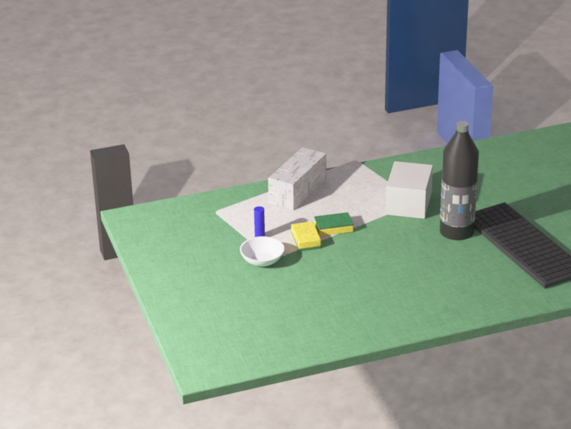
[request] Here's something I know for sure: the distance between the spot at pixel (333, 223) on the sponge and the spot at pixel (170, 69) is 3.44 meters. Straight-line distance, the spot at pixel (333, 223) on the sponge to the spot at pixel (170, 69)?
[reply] 3.44 meters
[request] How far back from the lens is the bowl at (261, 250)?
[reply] 4.35 meters
